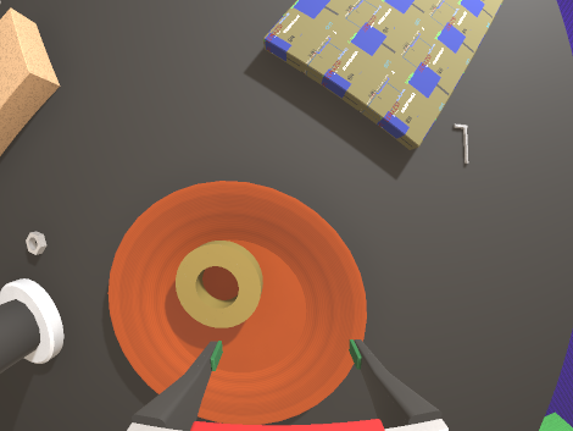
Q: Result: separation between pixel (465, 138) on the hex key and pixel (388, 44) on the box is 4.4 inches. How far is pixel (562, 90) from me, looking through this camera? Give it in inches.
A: 10.1 inches.
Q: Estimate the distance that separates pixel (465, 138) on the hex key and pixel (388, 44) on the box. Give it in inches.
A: 4.4 inches.
